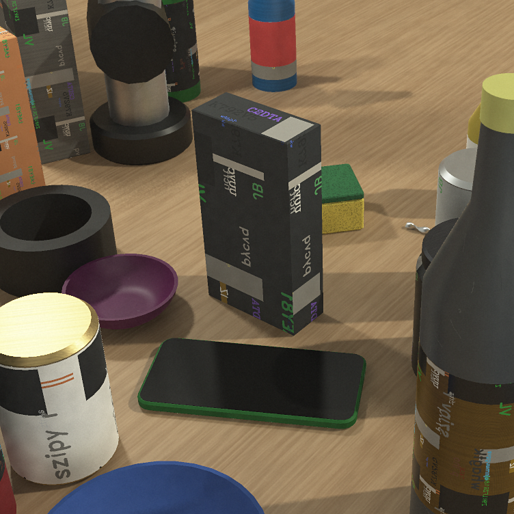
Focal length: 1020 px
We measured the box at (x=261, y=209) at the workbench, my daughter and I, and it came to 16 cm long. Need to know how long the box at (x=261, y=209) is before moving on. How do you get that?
Actual span = 16.0 cm (given)
No estimate is needed, so the answer is 16.0 cm.
